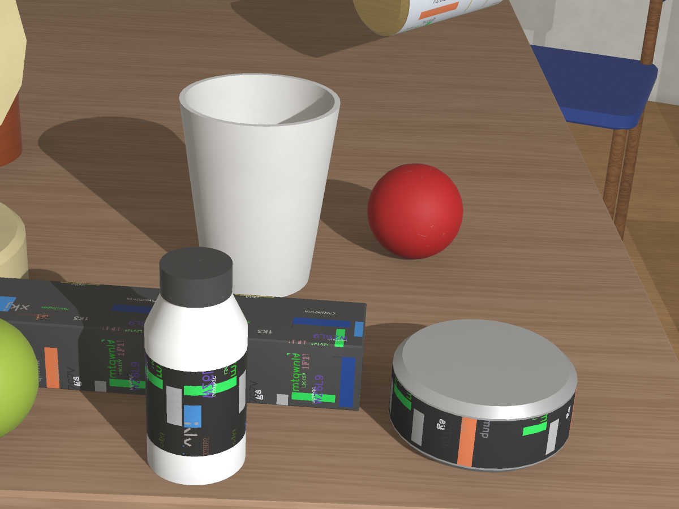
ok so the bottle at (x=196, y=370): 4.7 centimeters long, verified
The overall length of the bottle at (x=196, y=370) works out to 4.7 centimeters.
